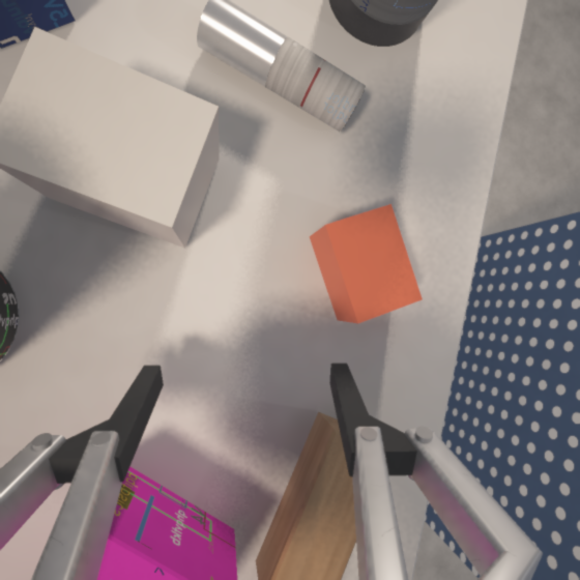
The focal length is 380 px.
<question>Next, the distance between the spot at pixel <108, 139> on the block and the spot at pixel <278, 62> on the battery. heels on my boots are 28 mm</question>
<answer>Around 77 mm.</answer>
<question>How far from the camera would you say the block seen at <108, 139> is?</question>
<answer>Around 116 mm.</answer>
